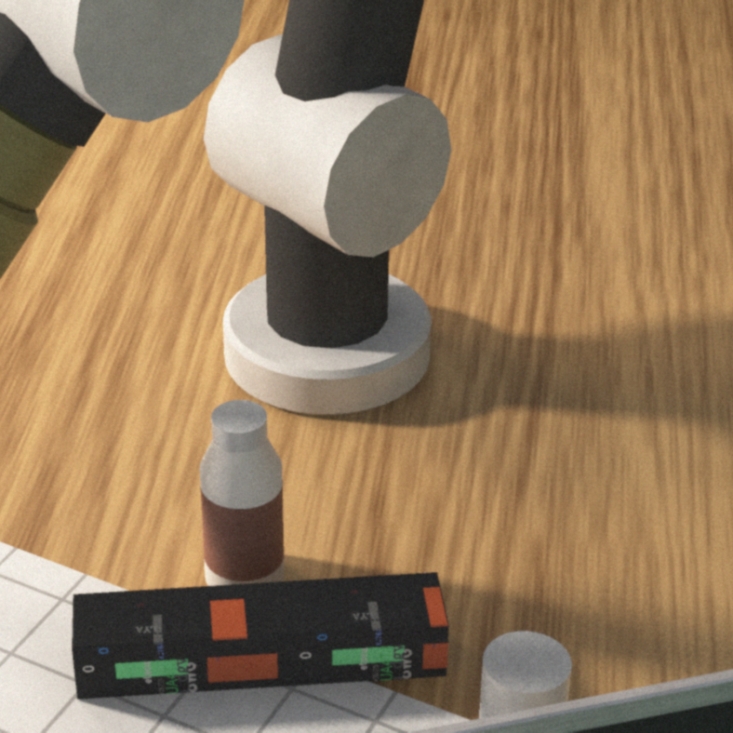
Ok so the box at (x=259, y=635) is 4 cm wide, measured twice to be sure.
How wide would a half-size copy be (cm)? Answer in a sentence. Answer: That would be 2 cm.
